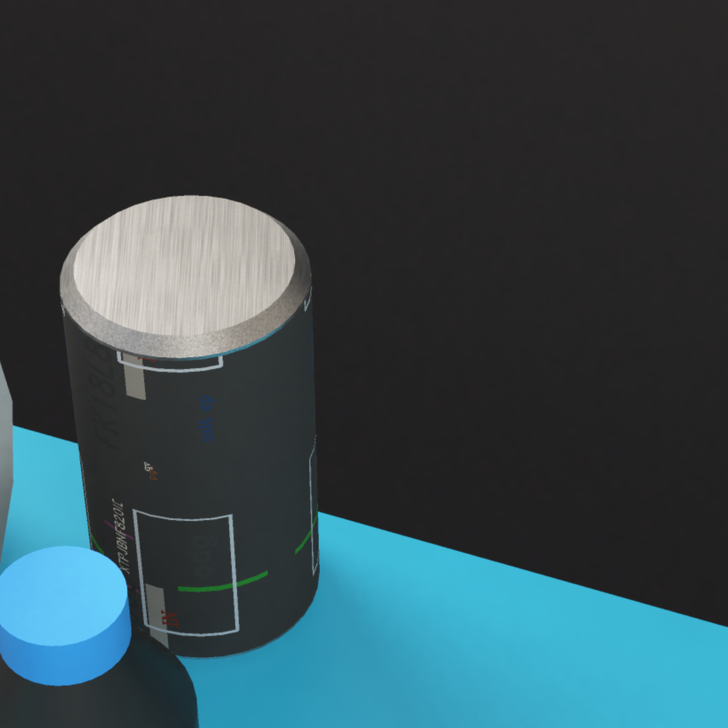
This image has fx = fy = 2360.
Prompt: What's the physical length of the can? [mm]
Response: 132 mm

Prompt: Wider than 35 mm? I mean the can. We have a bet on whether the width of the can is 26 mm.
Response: yes

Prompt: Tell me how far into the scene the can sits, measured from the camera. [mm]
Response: 608 mm

